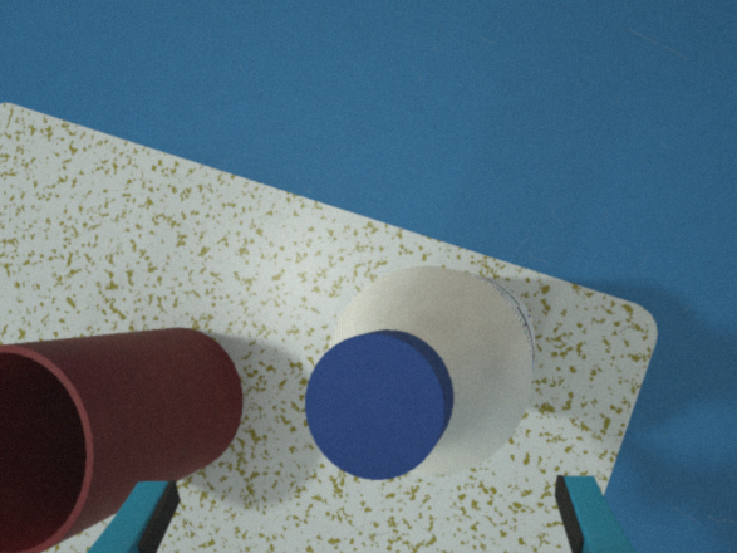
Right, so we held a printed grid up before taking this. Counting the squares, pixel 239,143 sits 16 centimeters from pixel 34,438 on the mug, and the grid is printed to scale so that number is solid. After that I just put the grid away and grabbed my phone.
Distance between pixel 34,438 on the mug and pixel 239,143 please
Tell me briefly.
Straight line: 16 centimeters.

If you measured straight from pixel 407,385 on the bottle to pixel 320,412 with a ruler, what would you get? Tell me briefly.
1.7 centimeters

